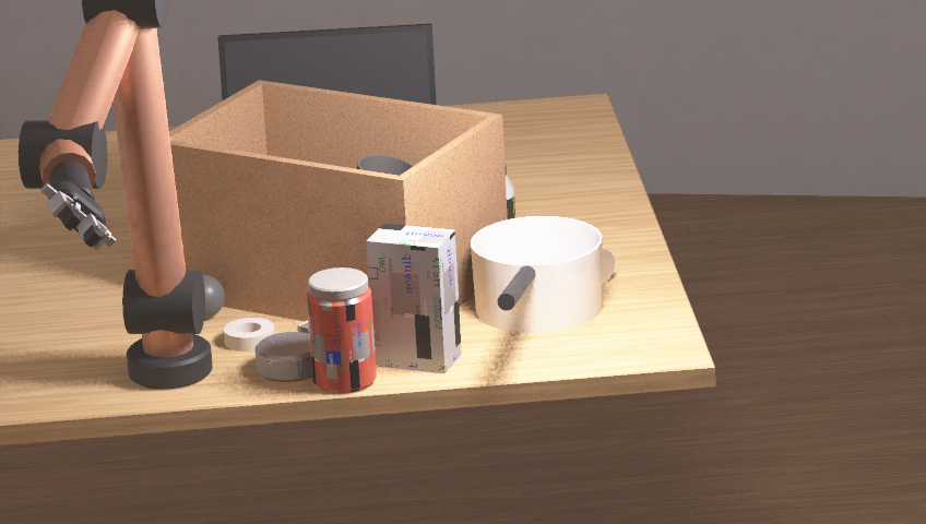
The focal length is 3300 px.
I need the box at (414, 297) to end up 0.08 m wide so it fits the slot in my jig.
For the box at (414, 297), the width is 0.11 m.
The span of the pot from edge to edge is 0.17 m.
